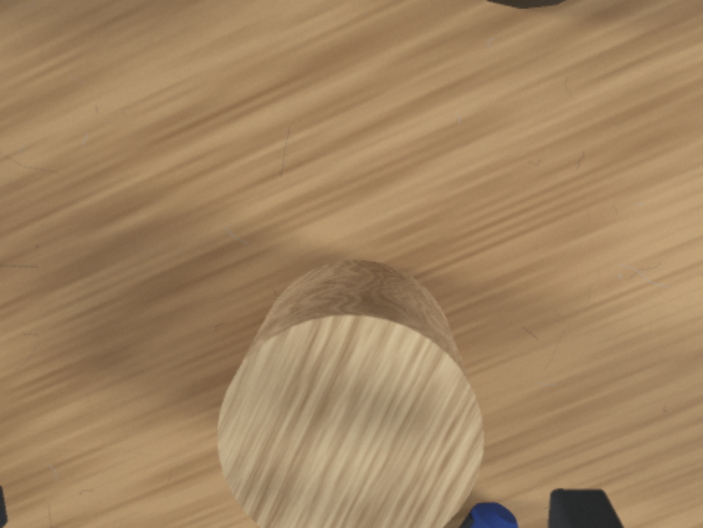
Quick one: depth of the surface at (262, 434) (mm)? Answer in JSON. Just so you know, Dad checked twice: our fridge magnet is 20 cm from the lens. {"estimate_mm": 138}
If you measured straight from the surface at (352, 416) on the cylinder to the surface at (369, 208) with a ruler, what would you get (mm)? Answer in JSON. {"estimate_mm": 64}
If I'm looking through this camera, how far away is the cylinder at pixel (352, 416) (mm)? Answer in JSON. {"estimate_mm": 137}
